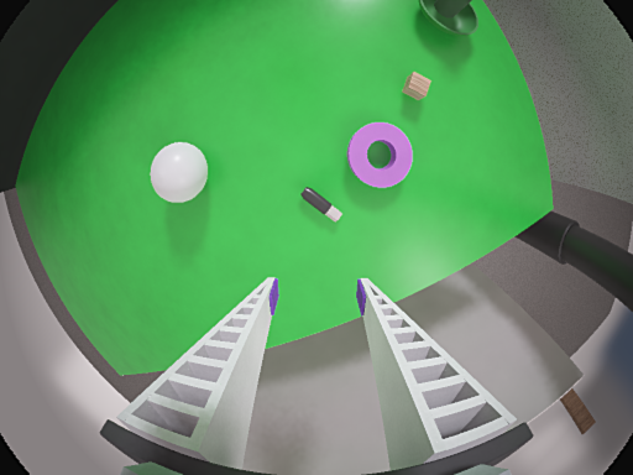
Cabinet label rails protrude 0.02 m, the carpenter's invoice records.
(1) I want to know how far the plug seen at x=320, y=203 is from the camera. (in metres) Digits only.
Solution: 0.246
